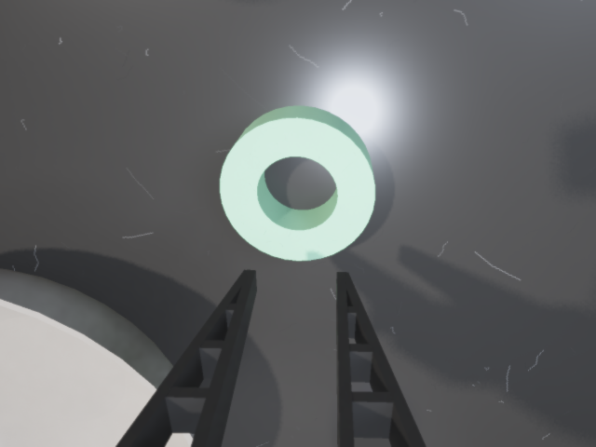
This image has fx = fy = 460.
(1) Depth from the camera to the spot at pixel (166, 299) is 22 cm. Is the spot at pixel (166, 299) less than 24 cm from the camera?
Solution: Yes.
